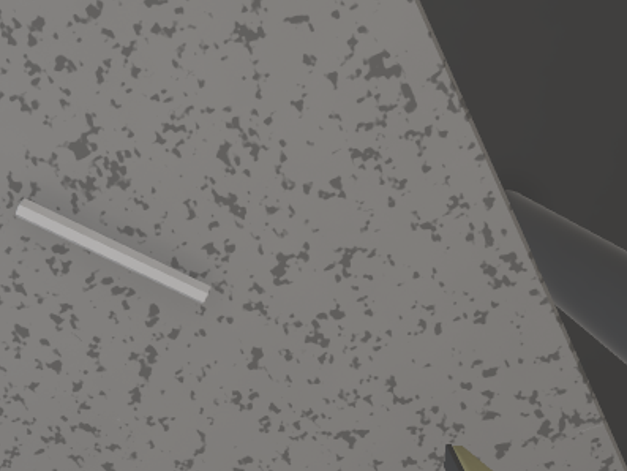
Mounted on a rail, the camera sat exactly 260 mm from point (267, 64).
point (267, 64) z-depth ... 260 mm.
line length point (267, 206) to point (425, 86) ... 73 mm.
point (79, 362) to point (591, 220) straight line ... 950 mm.
